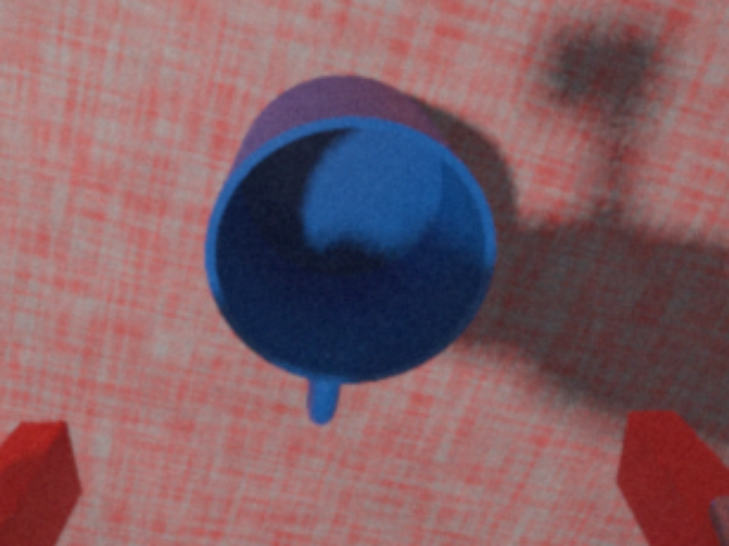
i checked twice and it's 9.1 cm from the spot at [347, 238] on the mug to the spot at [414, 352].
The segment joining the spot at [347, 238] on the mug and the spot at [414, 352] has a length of 9.1 cm.
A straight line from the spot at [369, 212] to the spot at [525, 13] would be 11.8 cm long.
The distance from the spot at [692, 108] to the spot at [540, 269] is 10.8 cm.
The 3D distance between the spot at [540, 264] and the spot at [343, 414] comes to 14 cm.
